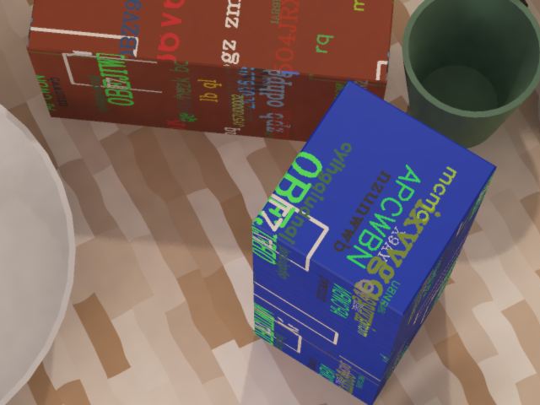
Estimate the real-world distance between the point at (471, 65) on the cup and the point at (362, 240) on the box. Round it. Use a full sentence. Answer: As the crow flies, the point at (471, 65) on the cup to the point at (362, 240) on the box is 10 inches.
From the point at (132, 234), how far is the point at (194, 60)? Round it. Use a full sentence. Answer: Taking depth into account, the point at (132, 234) and the point at (194, 60) are 5 inches apart.
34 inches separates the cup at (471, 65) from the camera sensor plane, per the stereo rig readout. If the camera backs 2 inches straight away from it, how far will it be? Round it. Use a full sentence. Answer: That comes to 36 inches.
